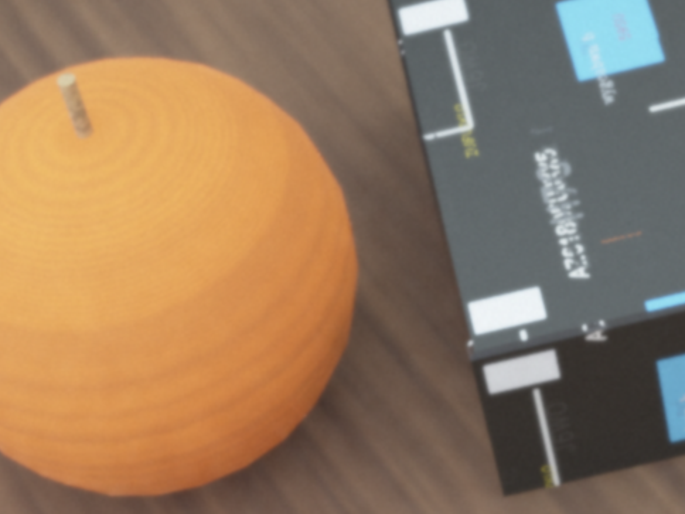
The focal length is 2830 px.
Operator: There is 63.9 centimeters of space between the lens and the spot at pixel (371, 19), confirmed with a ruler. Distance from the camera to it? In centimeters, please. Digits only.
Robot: 63.9
